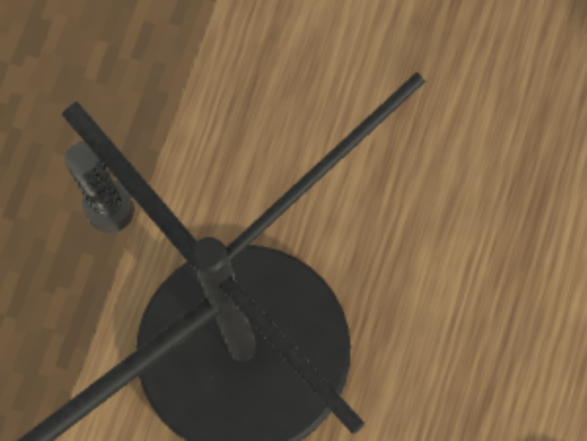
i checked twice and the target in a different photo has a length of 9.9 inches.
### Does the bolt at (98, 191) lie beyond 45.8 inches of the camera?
Nope

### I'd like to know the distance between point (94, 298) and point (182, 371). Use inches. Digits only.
35.1

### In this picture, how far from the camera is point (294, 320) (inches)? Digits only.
38.6

